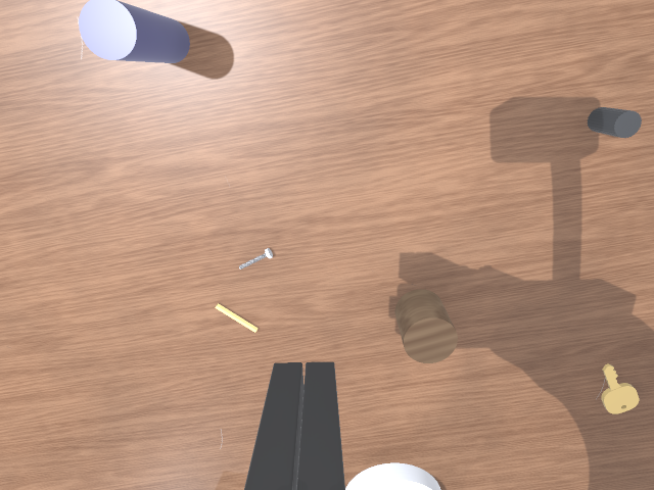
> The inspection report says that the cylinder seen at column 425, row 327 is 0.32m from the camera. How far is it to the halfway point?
0.16m
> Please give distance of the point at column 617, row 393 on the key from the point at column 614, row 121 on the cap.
0.252m
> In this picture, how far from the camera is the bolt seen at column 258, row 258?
0.344m
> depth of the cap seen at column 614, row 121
0.279m
